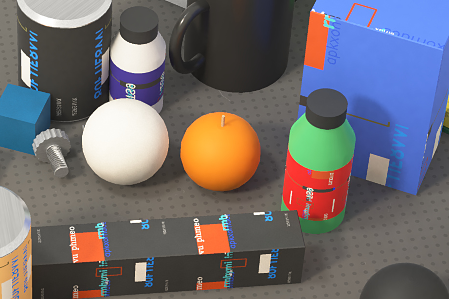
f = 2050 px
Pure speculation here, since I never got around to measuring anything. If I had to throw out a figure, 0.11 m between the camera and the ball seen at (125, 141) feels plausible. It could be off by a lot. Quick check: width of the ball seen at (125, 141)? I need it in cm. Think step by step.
Depth ≈ 155.9 cm
Edges: (86, 122), (163, 160)
Size in the image = √((163 - 86)² + (160 - 122)²) = 86 px
Actual size = depth · size in the image / focal length = 155.9 · 86 / 2050 = 6.5 cm
